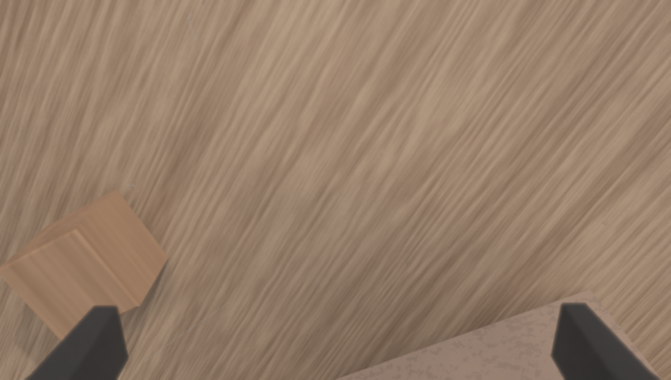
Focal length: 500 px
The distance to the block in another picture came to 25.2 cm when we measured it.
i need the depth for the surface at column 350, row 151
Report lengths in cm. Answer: The depth of the surface at column 350, row 151 is 13.9cm.
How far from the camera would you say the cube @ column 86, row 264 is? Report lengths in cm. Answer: The camera sees the cube @ column 86, row 264 at a depth of 12.3cm.
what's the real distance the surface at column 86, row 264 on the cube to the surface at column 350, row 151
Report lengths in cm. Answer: The Euclidean distance from the surface at column 86, row 264 on the cube to the surface at column 350, row 151 measures 7.3cm.
